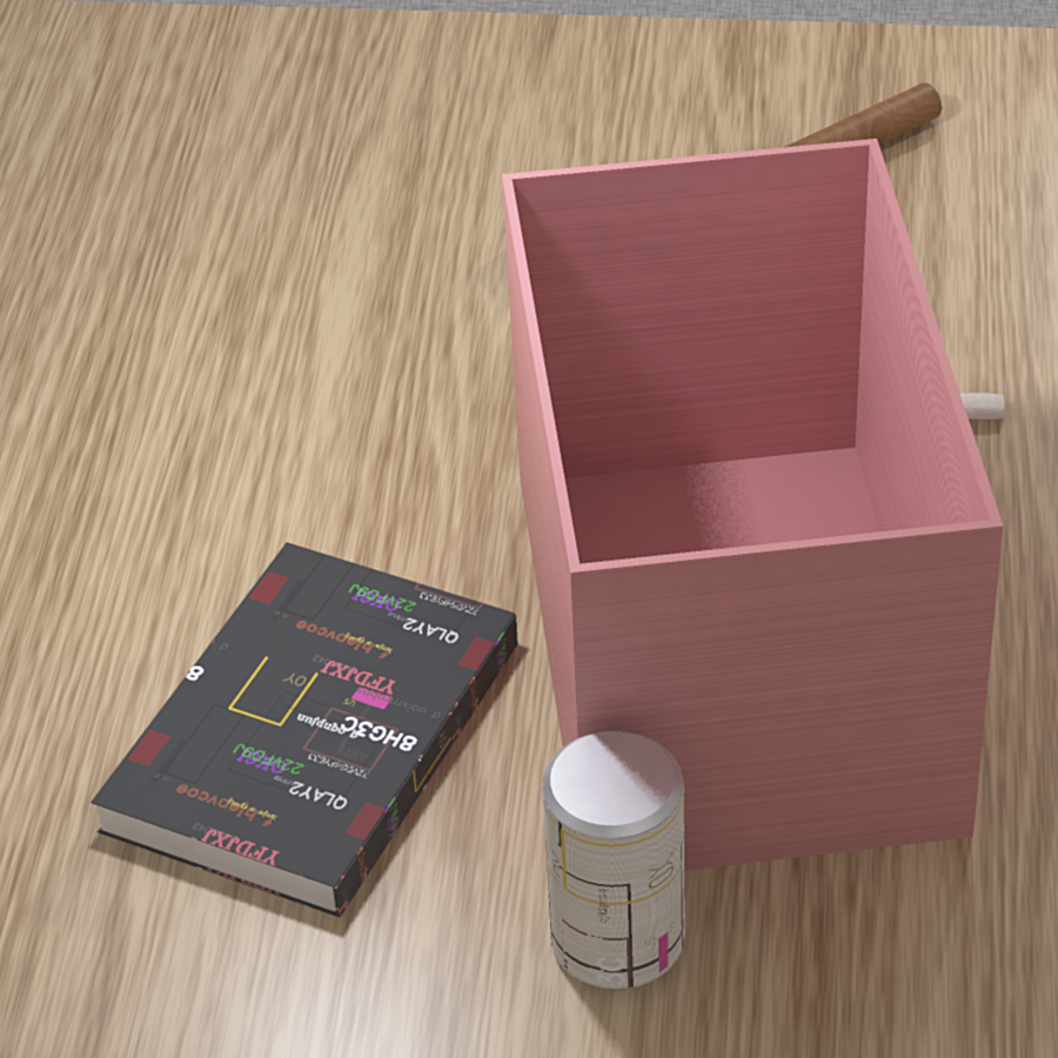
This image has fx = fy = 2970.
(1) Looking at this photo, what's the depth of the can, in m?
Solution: 1.38 m
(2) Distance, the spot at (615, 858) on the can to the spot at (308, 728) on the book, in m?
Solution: 0.24 m
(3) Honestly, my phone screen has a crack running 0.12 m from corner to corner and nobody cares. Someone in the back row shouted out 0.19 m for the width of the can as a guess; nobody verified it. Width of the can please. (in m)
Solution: 0.06 m
